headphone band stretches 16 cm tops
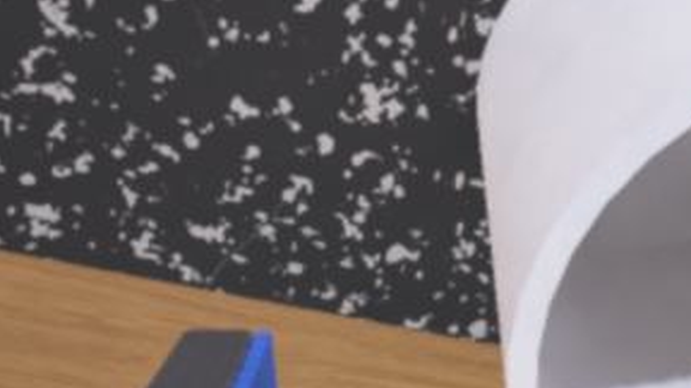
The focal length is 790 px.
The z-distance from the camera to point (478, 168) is 17.6 cm.
